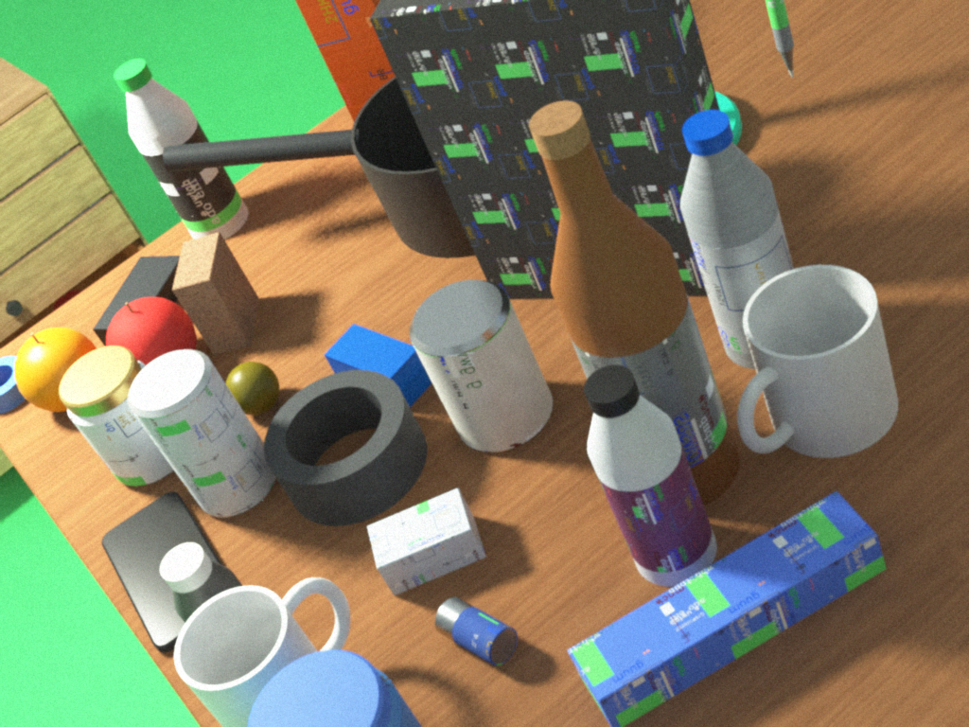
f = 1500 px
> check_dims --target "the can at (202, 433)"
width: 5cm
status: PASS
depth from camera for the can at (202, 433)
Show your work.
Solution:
Actual size ≈ 5.0 cm (as stated)
Edges: (166, 459), (240, 409)
Size in pixels = sqrt((240 - 166)^2 + (459 - 409)^2) = 89 px
Distance from the camera = focal length * actual size / size in pixels = 1500 * 5.0 / 89 = 84.3 cm
